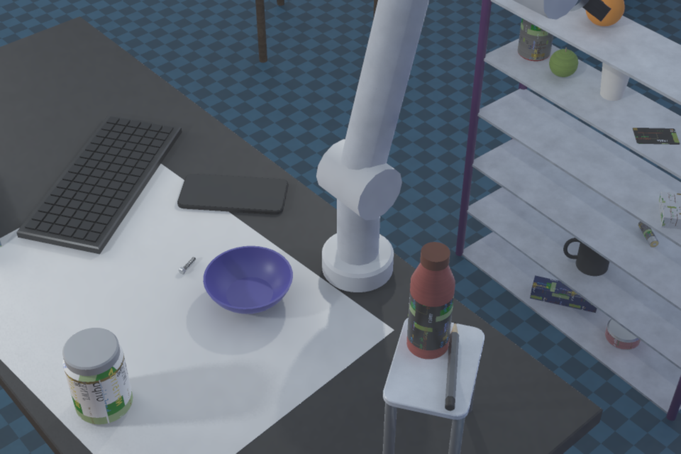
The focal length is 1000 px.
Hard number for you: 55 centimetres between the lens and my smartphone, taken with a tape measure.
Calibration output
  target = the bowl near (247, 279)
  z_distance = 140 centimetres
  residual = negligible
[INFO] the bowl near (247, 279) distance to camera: 140 centimetres.
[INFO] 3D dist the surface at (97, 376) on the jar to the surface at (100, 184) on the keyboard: 45 centimetres.
